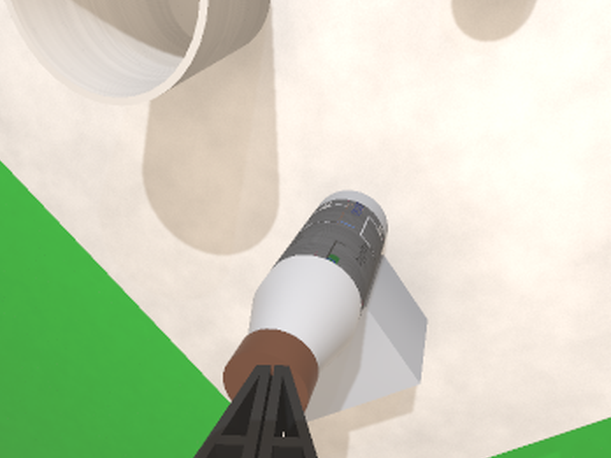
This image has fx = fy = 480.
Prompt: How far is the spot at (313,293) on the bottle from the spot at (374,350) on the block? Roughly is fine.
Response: about 8 centimeters

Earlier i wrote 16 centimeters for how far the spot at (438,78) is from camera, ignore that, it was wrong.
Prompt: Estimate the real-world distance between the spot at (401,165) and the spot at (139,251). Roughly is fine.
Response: about 19 centimeters

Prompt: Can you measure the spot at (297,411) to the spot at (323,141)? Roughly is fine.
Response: about 19 centimeters

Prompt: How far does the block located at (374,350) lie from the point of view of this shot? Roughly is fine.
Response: about 24 centimeters

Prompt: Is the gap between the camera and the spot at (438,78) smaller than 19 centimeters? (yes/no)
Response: no

